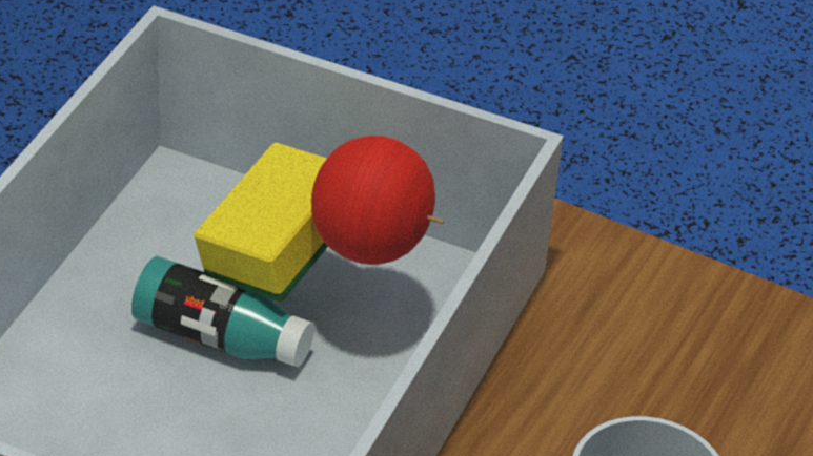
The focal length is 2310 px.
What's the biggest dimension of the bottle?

About 0.12 m.

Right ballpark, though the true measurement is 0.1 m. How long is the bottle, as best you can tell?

0.1 m.

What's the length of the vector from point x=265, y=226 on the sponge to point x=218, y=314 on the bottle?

About 0.05 m.

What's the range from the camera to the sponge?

About 1.22 m.

